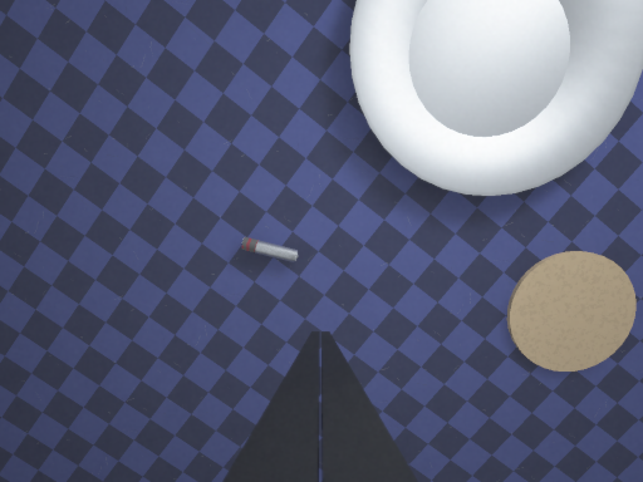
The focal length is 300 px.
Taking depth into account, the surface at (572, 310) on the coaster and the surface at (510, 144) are 15 centimeters apart.
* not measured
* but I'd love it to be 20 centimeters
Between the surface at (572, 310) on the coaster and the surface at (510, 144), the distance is 15 centimeters.
